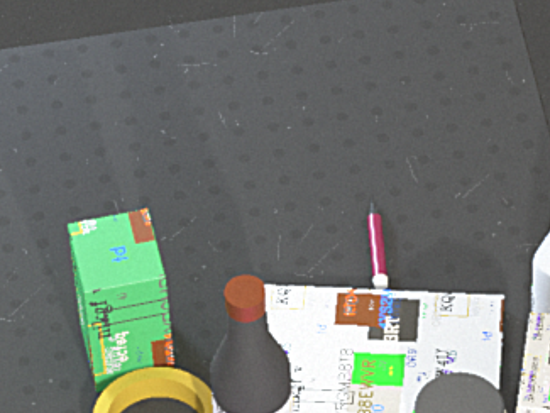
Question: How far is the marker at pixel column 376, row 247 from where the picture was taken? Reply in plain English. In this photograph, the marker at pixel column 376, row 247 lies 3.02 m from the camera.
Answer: 3.02 m.

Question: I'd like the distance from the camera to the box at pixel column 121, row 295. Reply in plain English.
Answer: The camera is 2.87 m from the box at pixel column 121, row 295.

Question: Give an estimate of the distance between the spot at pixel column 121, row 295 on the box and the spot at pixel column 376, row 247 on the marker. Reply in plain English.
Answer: 0.25 m

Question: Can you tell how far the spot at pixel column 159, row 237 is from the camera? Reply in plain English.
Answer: It's 3.05 m away.

